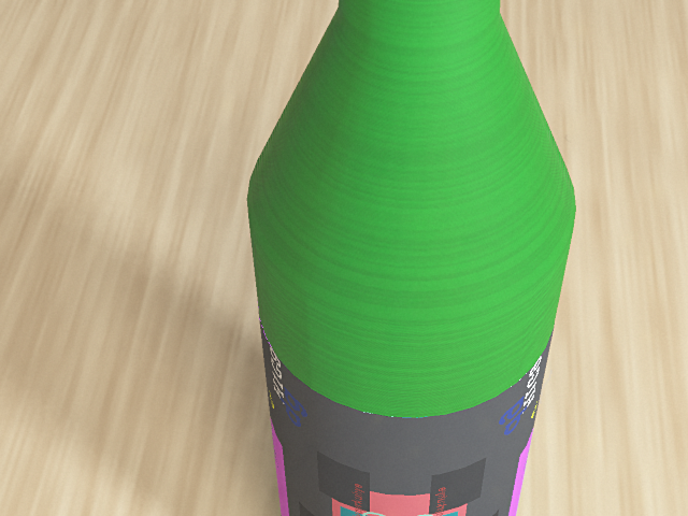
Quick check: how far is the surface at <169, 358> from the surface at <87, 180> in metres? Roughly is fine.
Measured point to point, the surface at <169, 358> and the surface at <87, 180> are 0.11 meters apart.

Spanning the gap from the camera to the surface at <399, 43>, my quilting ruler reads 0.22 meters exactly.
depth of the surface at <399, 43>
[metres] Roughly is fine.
The surface at <399, 43> sits 0.22 meters from the camera.

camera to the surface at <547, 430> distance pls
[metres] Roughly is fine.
Relative to the camera, the surface at <547, 430> sits at a depth of 0.45 meters.

